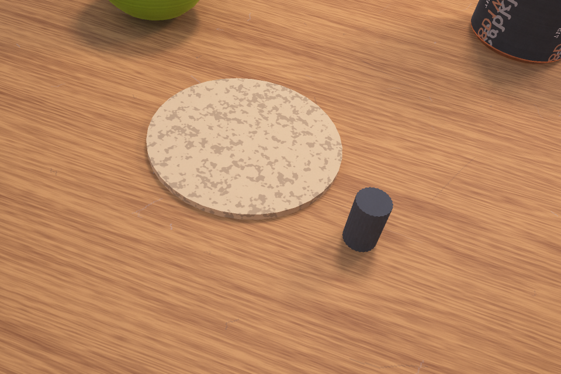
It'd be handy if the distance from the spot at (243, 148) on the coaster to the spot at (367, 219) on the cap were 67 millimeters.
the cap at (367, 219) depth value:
217 millimeters
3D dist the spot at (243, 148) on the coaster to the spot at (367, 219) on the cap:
82 millimeters
